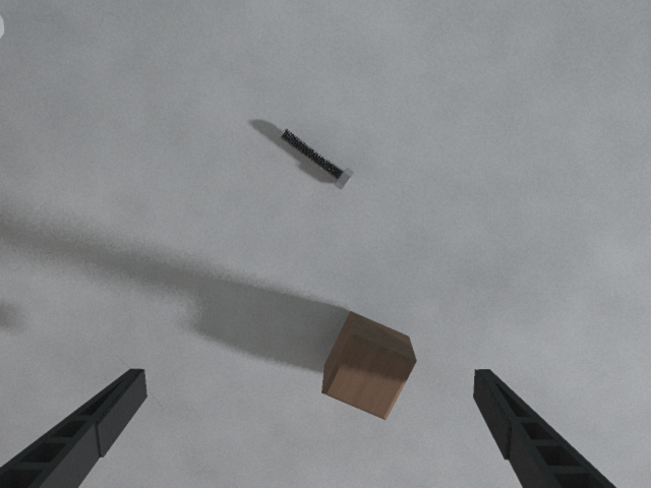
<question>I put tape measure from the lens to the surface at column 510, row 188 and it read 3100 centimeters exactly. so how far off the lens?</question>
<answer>It looks closer to 16.1 centimeters, so I'd double-check that 3100 centimeters.</answer>
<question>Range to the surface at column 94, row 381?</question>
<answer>Somewhere near 18.2 centimeters.</answer>
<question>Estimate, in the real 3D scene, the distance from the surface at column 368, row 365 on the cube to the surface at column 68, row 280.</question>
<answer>10.9 centimeters or so.</answer>
